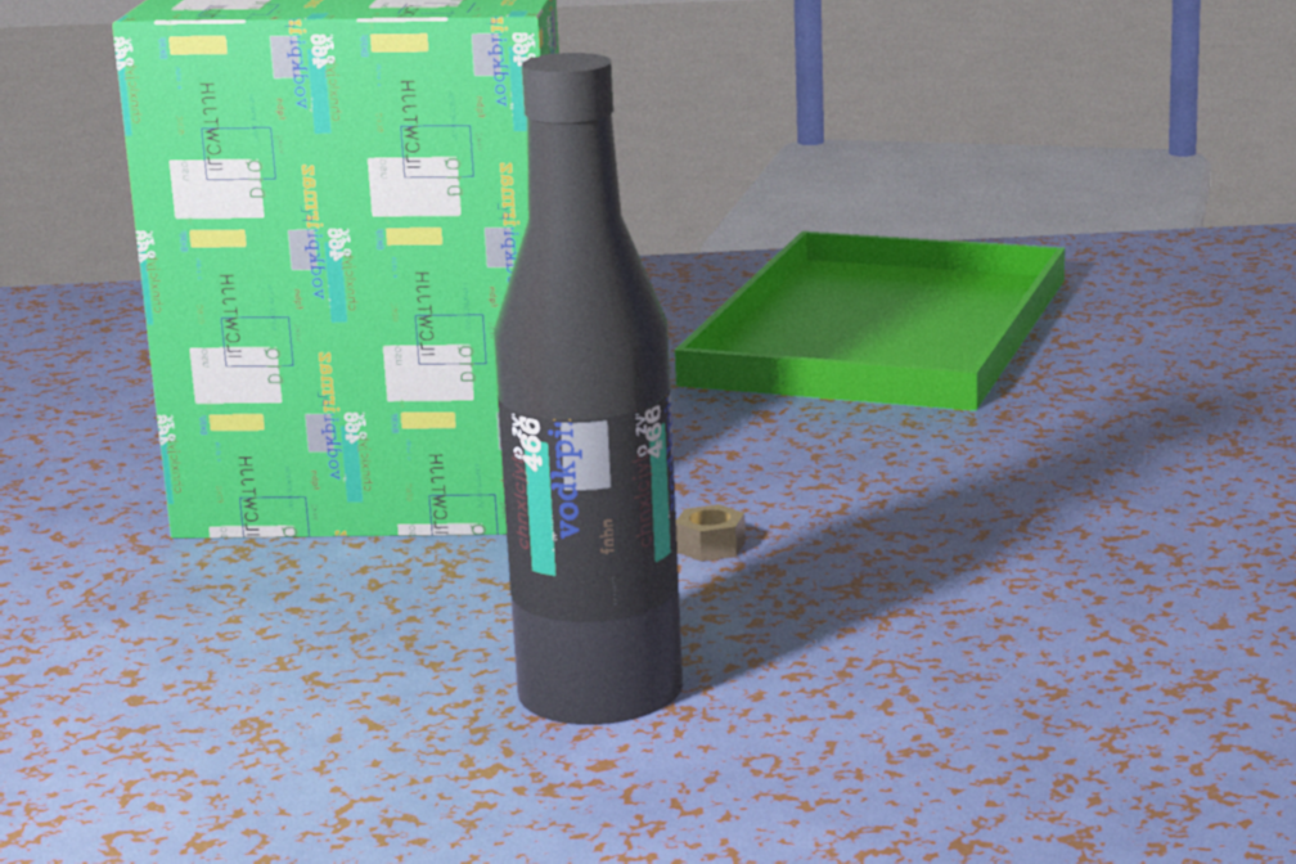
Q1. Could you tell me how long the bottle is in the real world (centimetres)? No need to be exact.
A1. 24

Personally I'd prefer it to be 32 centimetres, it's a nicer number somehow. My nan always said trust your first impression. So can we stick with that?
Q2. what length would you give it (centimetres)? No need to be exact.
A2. 24

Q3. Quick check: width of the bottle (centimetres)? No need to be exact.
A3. 6

